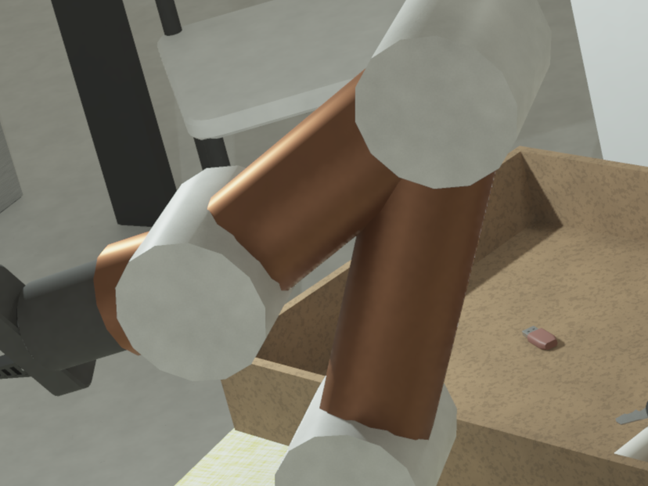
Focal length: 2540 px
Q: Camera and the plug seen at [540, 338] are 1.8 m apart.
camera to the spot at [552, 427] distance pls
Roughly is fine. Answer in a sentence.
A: The depth is 1.7 m.
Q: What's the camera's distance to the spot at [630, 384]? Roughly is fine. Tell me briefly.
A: 1.7 m.
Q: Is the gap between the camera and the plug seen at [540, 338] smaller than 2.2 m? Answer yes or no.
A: yes
